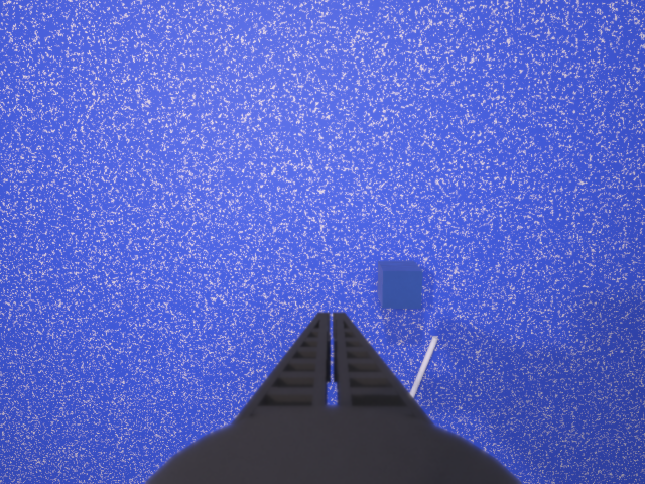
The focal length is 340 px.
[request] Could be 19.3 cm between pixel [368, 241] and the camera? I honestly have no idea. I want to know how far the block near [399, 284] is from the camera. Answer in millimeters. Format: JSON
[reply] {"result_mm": 236}
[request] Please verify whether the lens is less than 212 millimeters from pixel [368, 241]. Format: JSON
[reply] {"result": false}
